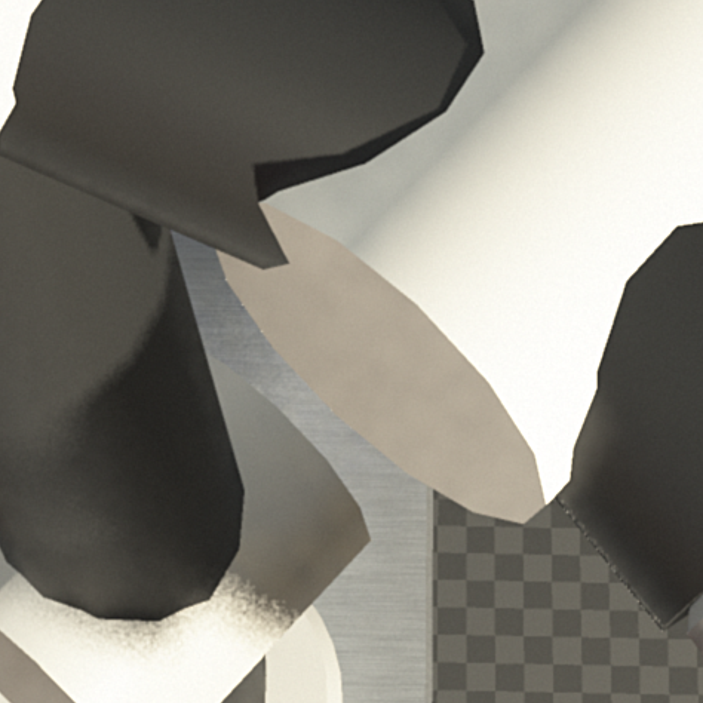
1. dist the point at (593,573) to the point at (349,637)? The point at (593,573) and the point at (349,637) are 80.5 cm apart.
80.5 cm
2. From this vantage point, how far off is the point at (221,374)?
about 68.1 cm
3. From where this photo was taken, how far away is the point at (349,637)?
about 84.7 cm
